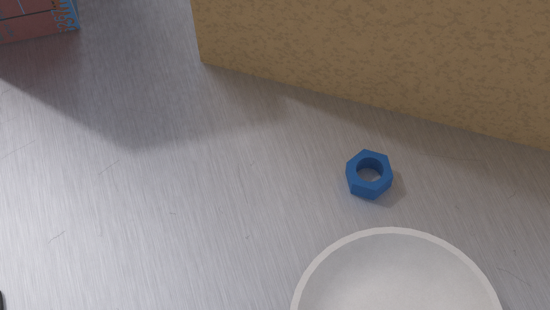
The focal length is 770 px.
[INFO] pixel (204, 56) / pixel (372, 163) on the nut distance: 103mm
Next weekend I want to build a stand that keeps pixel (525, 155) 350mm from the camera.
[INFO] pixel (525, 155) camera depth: 363mm
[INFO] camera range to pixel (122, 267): 339mm
